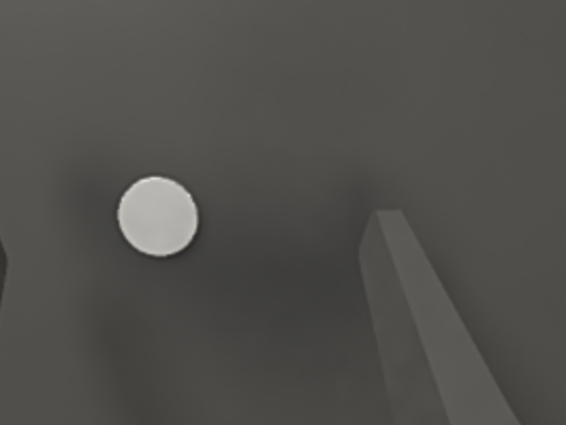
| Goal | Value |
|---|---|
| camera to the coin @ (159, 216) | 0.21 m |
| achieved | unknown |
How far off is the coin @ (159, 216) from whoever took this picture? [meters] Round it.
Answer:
Maybe 0.15 m.
